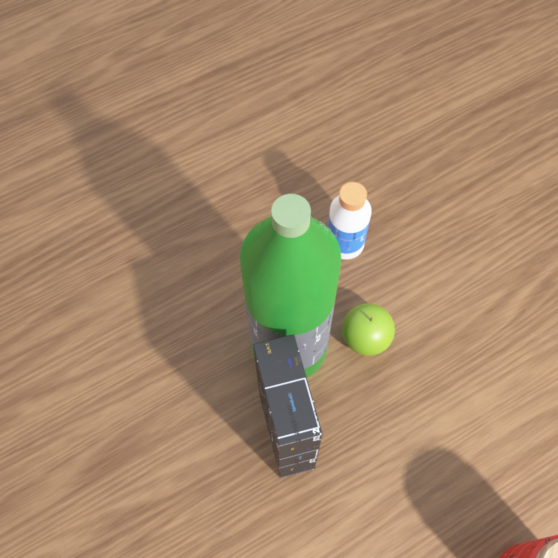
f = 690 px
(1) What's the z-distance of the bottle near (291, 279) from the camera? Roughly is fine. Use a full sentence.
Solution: Measured from the camera, the bottle near (291, 279) is 56 cm away.
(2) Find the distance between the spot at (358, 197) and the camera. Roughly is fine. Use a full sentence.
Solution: Seen from the camera, the spot at (358, 197) lies at a depth of 76 cm.
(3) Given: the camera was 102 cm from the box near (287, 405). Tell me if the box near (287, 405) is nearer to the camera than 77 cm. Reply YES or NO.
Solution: NO
